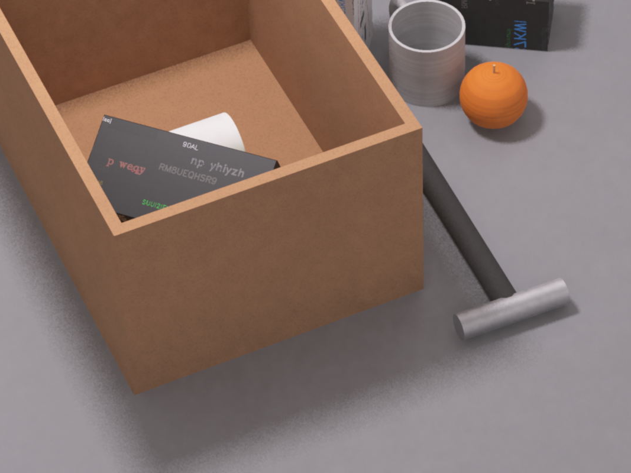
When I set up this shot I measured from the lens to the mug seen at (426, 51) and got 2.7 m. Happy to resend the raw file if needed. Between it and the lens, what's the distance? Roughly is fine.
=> 2.7 m
